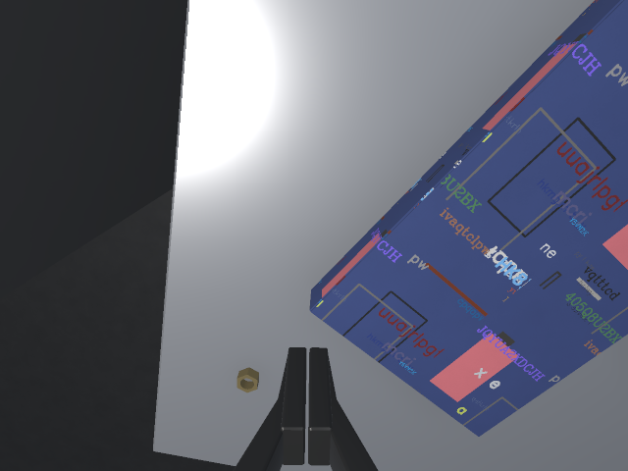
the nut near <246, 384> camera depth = 296 millimeters.
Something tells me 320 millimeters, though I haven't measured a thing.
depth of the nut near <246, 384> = 296 millimeters.
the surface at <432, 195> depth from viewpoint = 210 millimeters.
